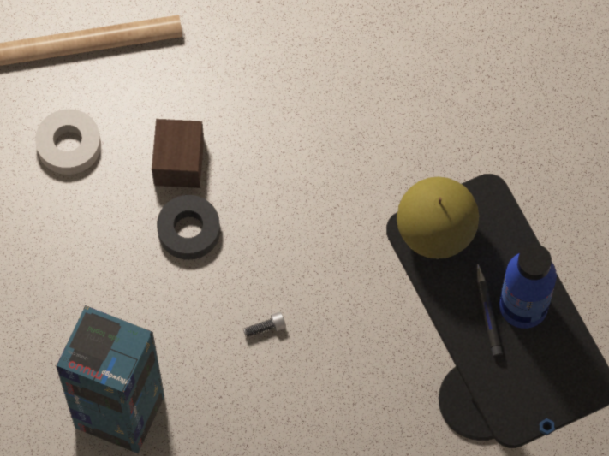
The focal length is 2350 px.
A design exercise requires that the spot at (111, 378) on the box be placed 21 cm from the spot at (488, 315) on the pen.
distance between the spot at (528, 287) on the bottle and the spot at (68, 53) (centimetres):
72
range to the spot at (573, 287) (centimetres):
252
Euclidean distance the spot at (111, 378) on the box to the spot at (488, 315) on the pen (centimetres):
37
